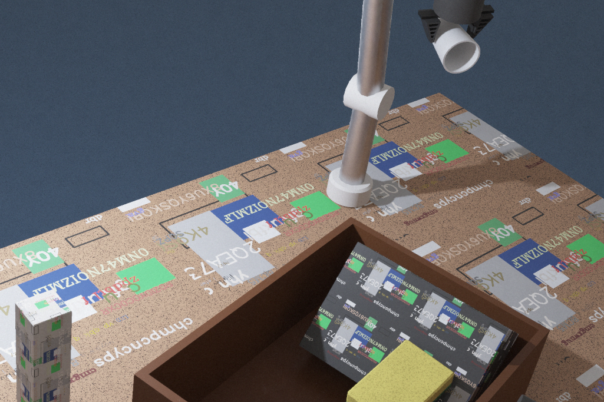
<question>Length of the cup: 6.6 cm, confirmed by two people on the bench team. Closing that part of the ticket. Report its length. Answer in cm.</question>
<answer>6.6</answer>
